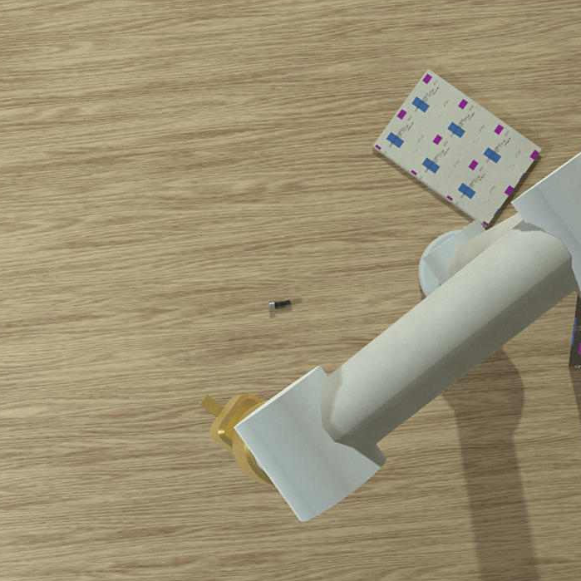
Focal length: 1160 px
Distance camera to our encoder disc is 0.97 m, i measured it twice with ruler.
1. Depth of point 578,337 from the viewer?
1.424 m.
